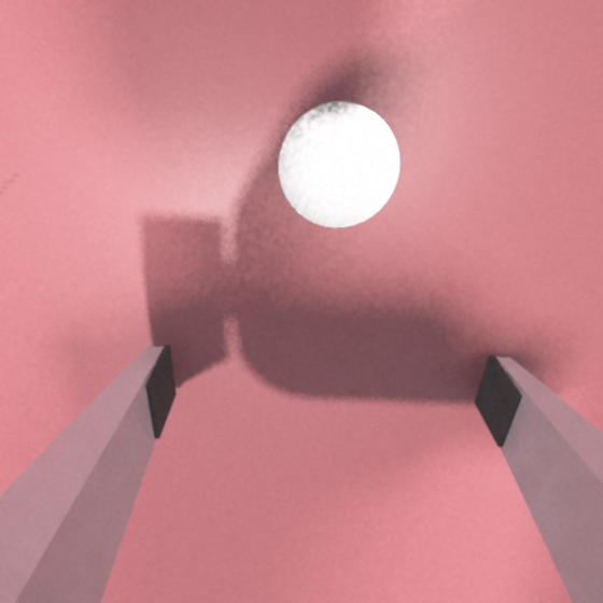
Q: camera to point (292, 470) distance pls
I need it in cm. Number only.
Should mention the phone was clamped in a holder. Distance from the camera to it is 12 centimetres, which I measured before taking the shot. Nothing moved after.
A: 12
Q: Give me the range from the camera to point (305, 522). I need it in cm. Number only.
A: 13
